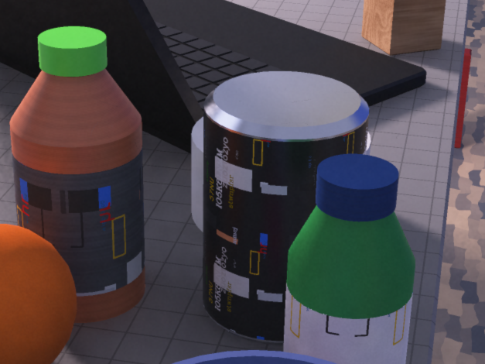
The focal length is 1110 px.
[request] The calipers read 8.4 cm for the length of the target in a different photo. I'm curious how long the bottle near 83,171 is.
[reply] Approx. 13.8 cm.
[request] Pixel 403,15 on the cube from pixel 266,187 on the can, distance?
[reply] Approx. 42.2 cm.
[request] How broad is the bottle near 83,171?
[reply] Approx. 5.8 cm.
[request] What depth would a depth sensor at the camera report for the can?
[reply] Approx. 47.5 cm.
